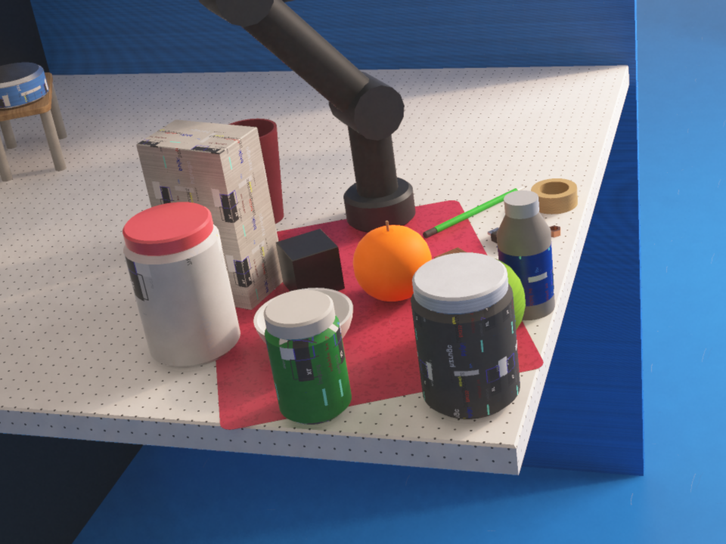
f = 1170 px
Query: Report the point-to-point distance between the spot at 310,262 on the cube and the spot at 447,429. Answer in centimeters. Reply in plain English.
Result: The vector from the spot at 310,262 on the cube to the spot at 447,429 has a length of 26 cm.
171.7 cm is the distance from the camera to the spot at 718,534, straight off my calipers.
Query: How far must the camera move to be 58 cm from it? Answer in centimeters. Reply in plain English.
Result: That would be 113.7 cm.
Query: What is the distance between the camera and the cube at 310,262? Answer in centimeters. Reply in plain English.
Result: Along the camera's viewing axis, the cube at 310,262 is 107.7 cm out.
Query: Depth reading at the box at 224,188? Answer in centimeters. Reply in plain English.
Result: The box at 224,188 is at a depth of 103.3 cm.
